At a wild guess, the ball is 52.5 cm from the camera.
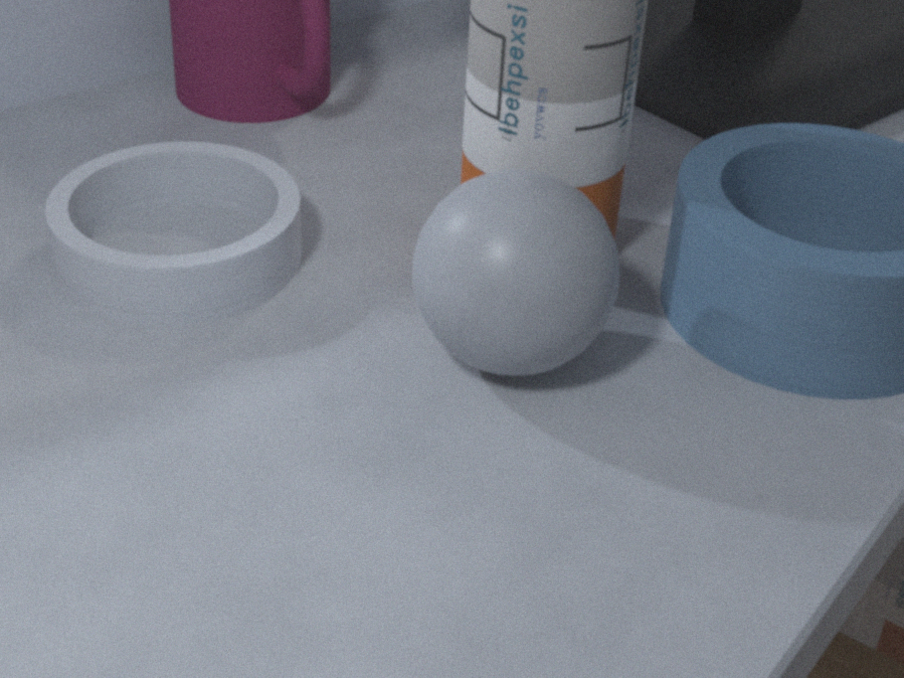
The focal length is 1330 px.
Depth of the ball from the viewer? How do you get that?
Actual span ≈ 6.4 cm
Edges: (413, 272), (619, 272)
Span in pixels = 619 - 413 = 206 px
Depth = focal length * actual span / span in pixels = 1330 * 6.4 / 206 = 41.3 cm
